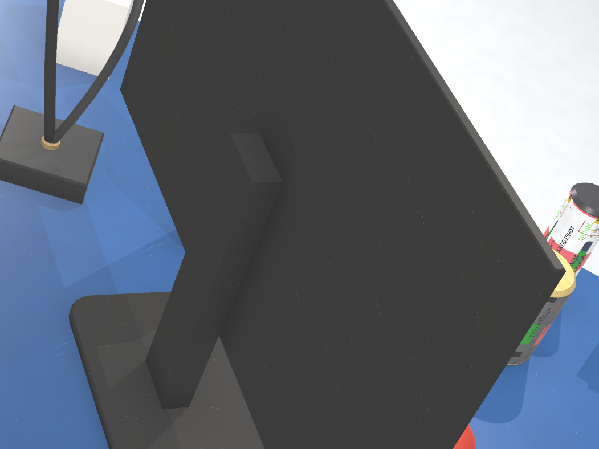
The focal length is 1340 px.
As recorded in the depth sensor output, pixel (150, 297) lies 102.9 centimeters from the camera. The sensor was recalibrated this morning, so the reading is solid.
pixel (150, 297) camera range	102.9 centimeters
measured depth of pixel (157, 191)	113.4 centimeters
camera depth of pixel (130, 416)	93.9 centimeters
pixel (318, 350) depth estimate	78.8 centimeters
